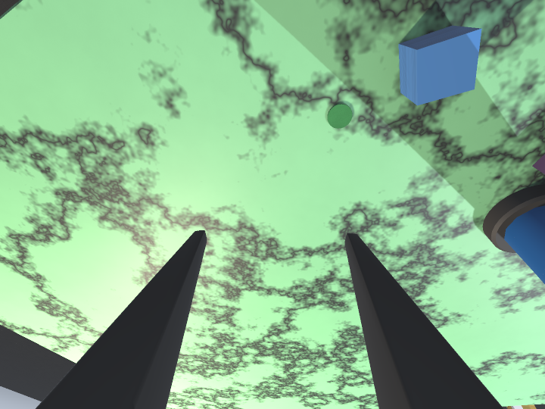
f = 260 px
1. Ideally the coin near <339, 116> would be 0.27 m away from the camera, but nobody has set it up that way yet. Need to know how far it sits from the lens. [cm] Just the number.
24.5
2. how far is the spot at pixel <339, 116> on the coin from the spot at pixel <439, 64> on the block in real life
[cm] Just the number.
8.4
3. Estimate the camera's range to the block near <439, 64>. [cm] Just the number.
18.3
